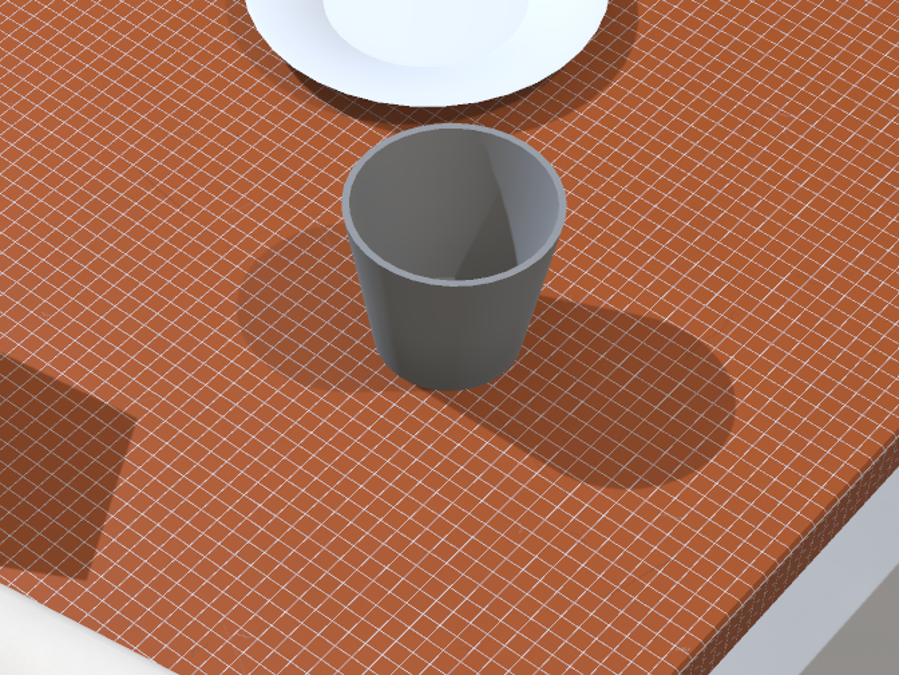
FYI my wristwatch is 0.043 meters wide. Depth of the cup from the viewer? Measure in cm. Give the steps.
True span ≈ 8.5 cm
Opposite edges: (344, 218), (541, 286)
Span in pixels = √((541 - 344)² + (286 - 218)²) = 208 px
Focal length ≈ 2890 px
Distance from the camera = focal length · true span / span in pixels = 2890 · 8.5 / 208 = 118.1 cm
